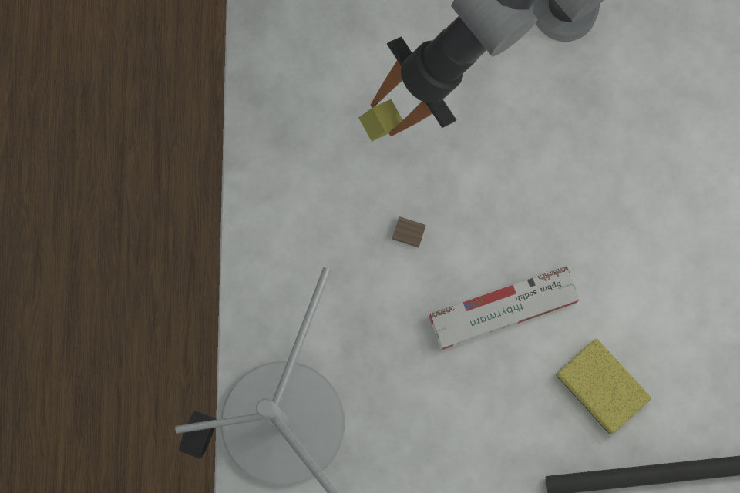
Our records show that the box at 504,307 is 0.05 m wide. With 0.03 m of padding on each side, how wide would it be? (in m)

0.11

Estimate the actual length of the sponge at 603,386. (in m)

0.11

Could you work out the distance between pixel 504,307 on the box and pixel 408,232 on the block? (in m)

0.16

